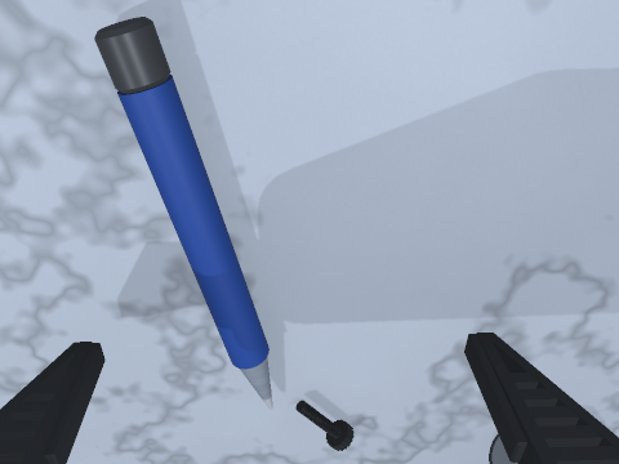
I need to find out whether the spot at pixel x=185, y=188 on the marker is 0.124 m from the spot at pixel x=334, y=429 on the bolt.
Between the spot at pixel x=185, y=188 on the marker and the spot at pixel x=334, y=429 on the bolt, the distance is 0.102 m.
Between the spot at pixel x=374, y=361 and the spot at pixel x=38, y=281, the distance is 0.102 m.
